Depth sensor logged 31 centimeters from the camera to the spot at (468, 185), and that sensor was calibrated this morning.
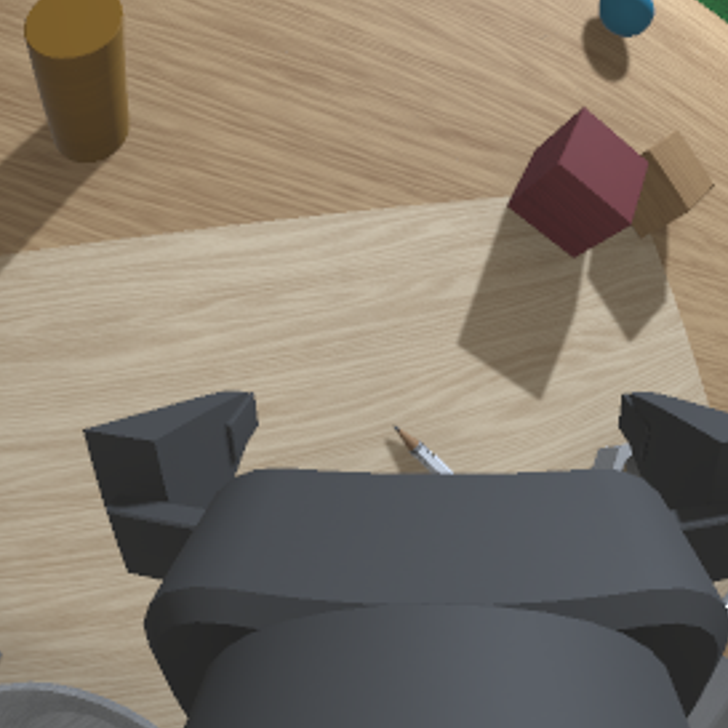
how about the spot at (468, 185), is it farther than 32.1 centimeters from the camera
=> No
